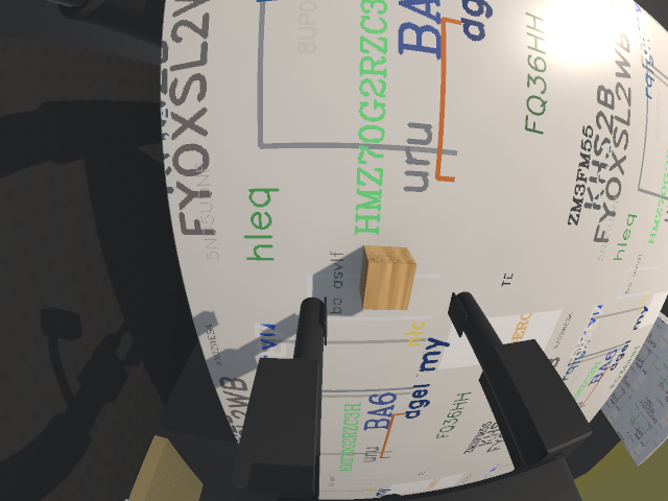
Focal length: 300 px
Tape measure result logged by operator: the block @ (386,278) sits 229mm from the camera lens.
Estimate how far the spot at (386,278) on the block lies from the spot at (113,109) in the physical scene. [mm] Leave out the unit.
790
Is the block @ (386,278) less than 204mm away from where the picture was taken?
no
